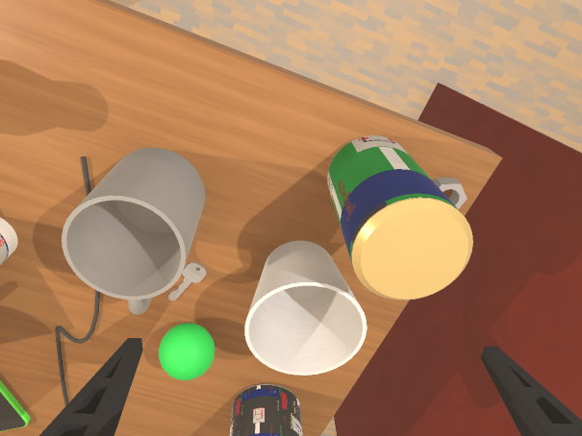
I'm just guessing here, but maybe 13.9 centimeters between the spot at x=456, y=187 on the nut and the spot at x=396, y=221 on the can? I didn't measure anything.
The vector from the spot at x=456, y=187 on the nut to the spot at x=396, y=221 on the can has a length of 13.7 centimeters.
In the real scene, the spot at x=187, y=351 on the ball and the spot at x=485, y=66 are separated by 117.7 centimeters, point to point.
